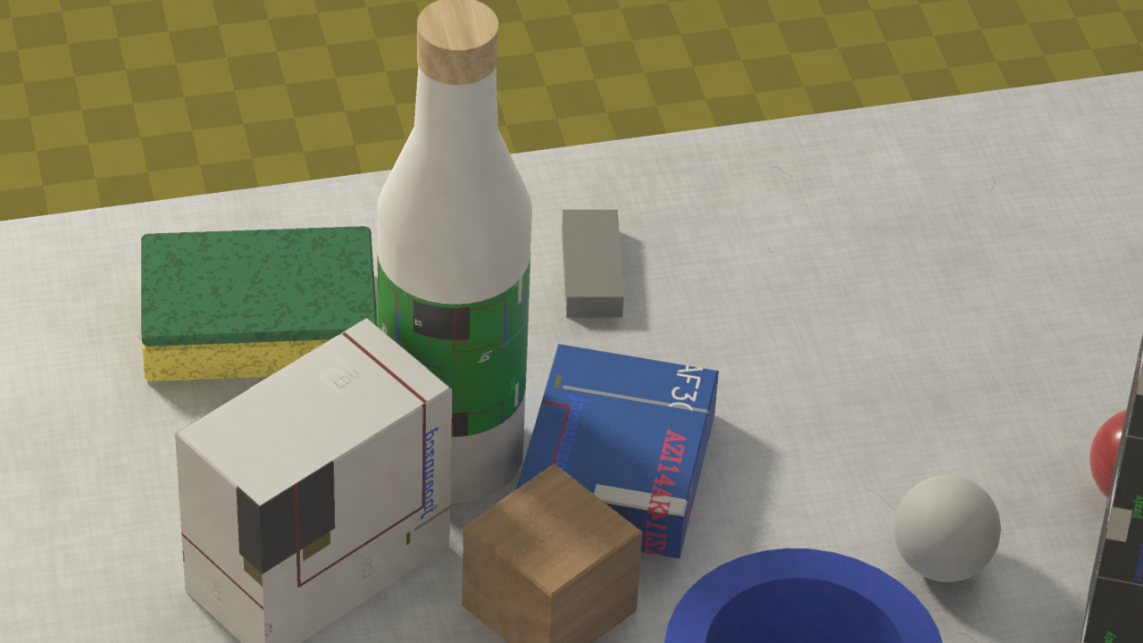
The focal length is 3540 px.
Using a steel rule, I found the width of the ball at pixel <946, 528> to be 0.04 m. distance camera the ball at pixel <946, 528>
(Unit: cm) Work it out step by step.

True size ≈ 4.0 cm, as given
Edge pixels: (894, 528), (1000, 528)
Apparent size = 1000 - 894 = 106 px
Distance = focal length × true size / apparent size = 3540 × 4.0 / 106 = 133.6 cm
